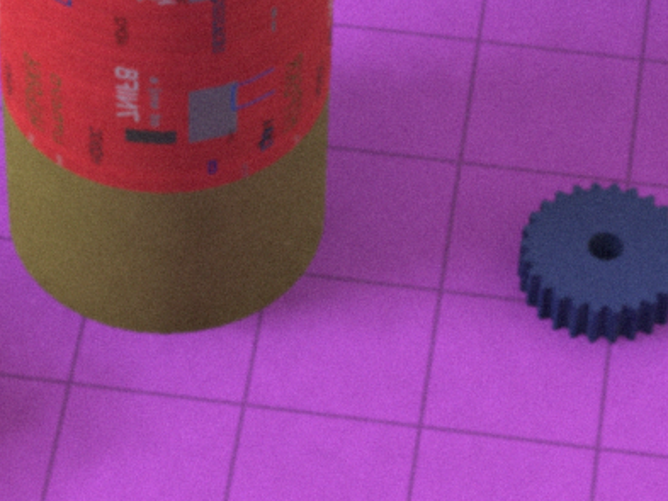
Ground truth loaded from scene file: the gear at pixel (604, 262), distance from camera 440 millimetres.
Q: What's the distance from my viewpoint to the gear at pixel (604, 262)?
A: 440 millimetres.
